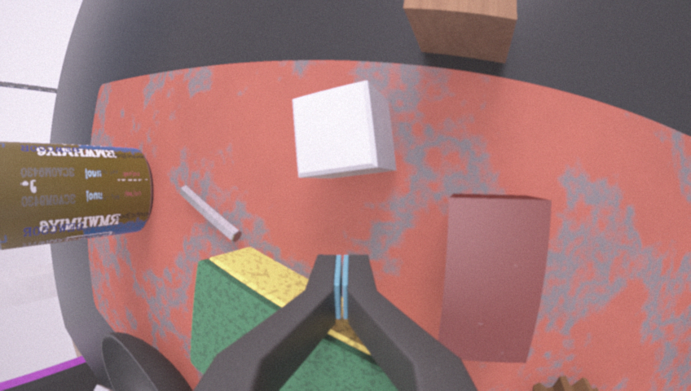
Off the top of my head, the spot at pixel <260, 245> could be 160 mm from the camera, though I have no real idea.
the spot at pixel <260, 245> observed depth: 145 mm
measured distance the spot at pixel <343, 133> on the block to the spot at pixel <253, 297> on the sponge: 68 mm
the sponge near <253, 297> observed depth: 103 mm
